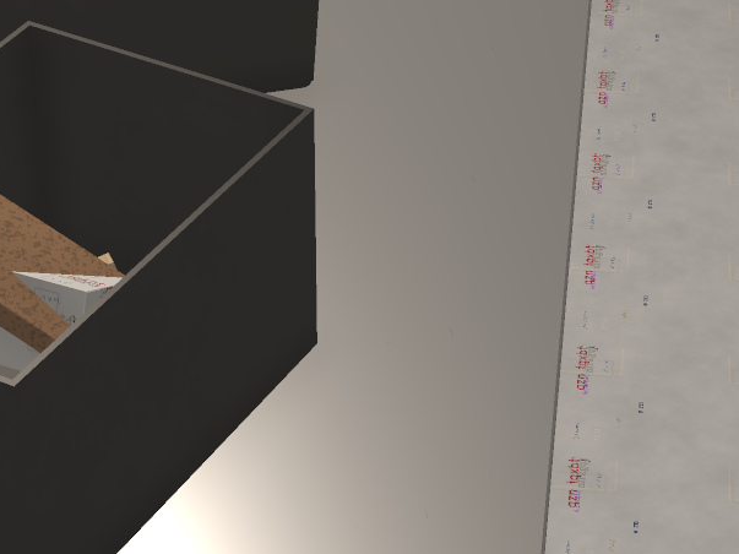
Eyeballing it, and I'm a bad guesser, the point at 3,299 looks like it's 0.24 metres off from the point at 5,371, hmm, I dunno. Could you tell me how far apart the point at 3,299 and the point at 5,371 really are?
approx. 0.21 metres

